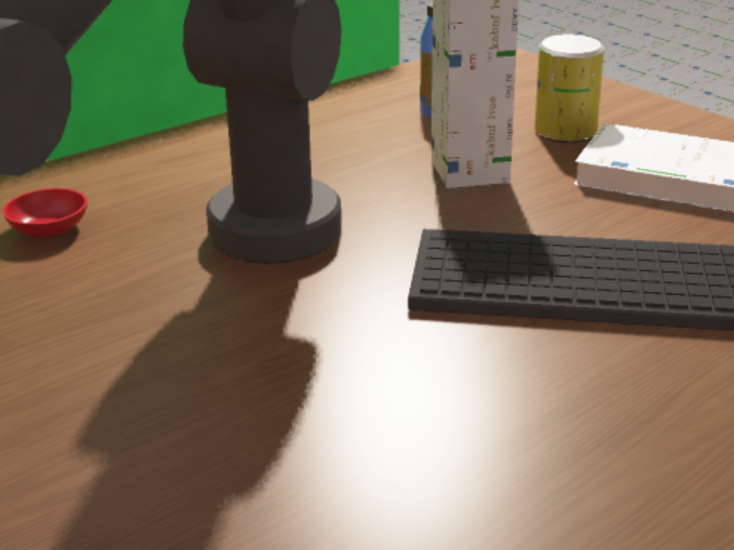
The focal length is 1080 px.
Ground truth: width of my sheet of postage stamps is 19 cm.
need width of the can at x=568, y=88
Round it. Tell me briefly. Approximately 7 cm.
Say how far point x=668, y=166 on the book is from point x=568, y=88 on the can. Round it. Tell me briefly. roughly 16 cm
